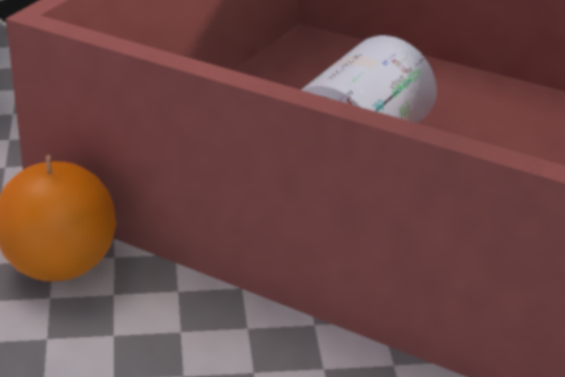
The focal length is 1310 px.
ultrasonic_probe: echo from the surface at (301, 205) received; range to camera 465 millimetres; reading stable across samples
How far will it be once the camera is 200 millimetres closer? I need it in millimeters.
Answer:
265 millimetres.
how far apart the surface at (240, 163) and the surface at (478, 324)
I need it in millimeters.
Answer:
99 millimetres.
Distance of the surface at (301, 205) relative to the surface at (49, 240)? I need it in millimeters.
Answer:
94 millimetres.
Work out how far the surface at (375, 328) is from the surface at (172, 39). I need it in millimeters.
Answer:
186 millimetres.
